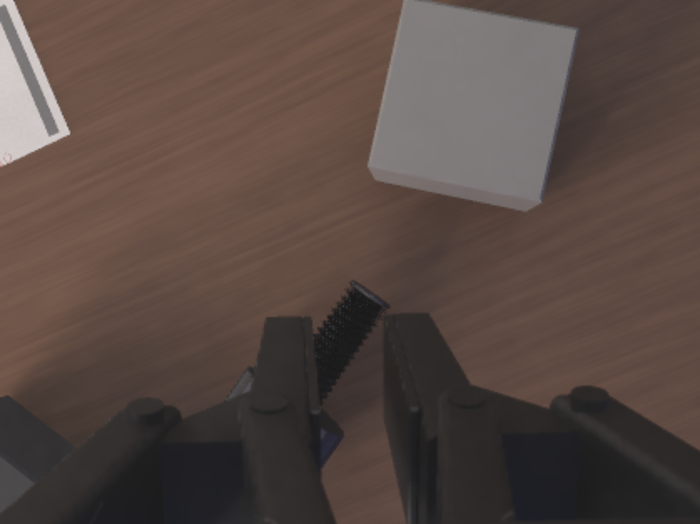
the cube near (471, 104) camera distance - 232 mm.
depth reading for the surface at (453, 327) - 270 mm.
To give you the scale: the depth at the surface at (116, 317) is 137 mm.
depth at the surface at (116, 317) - 137 mm.
